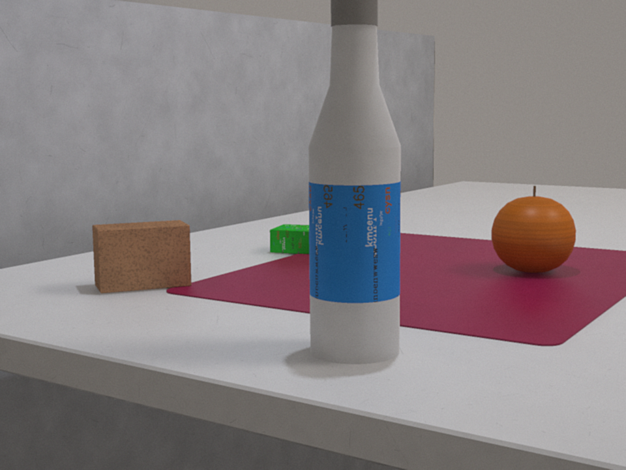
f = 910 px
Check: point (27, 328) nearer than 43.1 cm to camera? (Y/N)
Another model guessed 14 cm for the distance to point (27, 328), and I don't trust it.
N
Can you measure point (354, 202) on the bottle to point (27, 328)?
Straight line: 28 cm.
